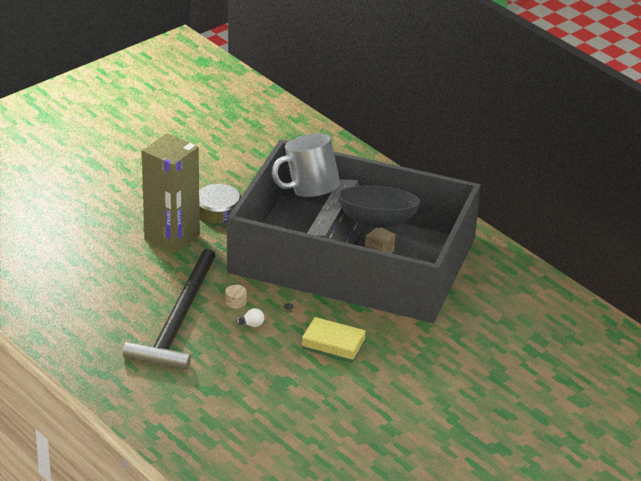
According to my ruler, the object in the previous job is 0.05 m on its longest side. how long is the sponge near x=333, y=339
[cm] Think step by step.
Distance ≈ 319.8 cm
Opposite edges: (305, 332), (361, 347)
Apparent size = sqrt((361 - 305)^2 + (347 - 332)^2) = 58 px
Focal length ≈ 1920 px
Actual size = distance * apparent size / focal length = 319.8 * 58 / 1920 = 9.7 cm
